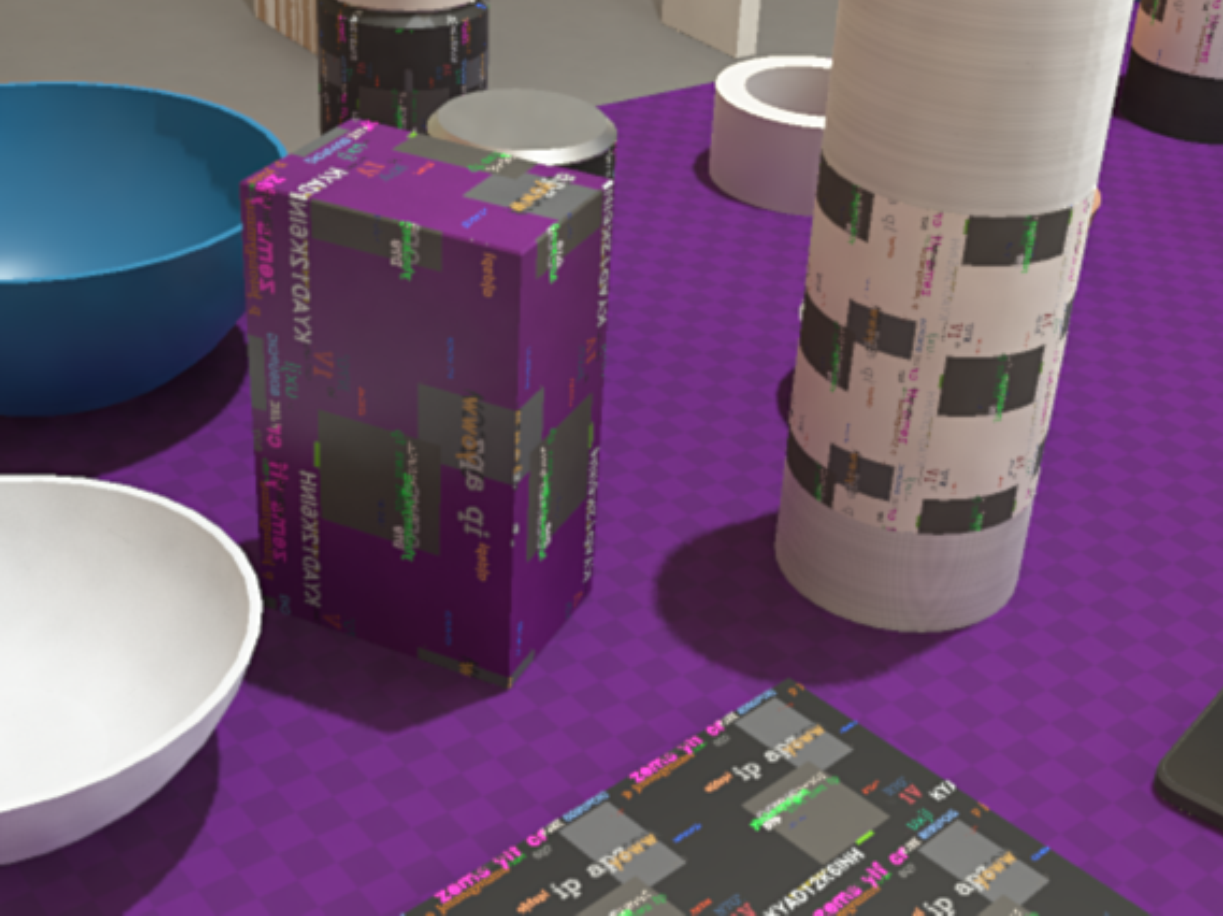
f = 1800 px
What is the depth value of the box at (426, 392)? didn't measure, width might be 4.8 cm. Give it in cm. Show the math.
True span ≈ 10.9 cm
Endpoints: (253, 394), (601, 413)
Apparent span = sqrt((601 - 253)^2 + (413 - 394)^2) = 349 px
Distance from the camera = focal length * true span / apparent span = 1800 * 10.9 / 349 = 56.2 cm
